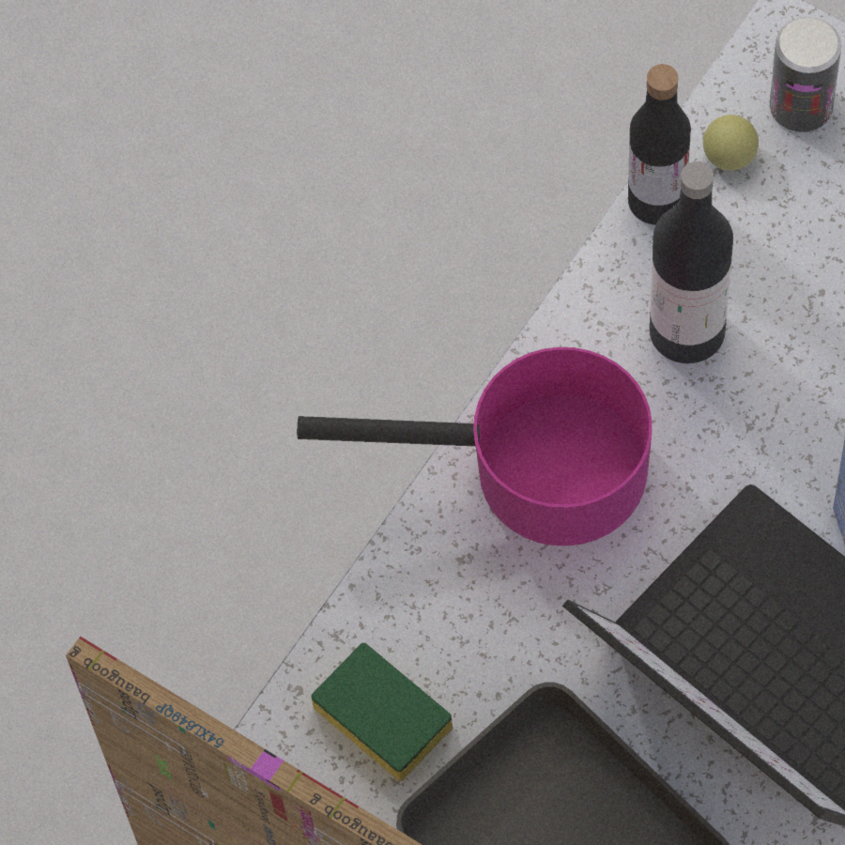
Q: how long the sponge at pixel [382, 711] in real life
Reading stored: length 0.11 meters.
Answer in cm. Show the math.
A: Actual size = 11.0 cm (given)
There's nothing to calculate: the length is 11.0 cm.
